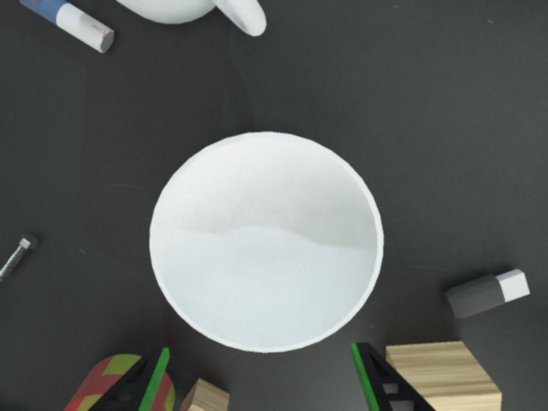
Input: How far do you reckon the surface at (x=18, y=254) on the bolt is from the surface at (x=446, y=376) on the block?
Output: ~0.29 meters
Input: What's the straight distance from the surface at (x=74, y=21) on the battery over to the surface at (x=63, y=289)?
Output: ~0.175 meters
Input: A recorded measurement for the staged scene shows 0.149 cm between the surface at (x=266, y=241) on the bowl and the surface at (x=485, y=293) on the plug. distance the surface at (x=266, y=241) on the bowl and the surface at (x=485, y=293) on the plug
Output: I think there's been a mix-up: it looks like 0.149 meters, not 0.149 cm.
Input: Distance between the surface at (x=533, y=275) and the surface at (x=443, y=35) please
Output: ~0.172 meters
